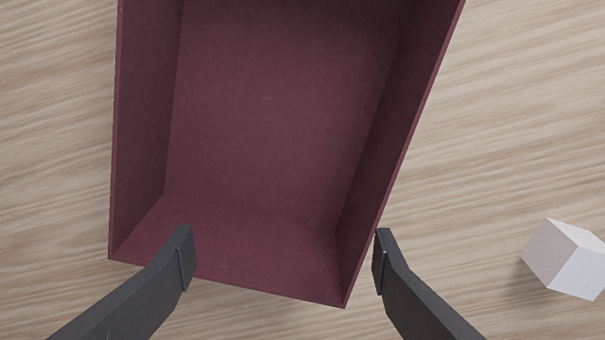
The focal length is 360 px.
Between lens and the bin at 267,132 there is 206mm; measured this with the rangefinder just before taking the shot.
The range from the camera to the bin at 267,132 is 206mm.
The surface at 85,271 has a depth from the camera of 252mm.
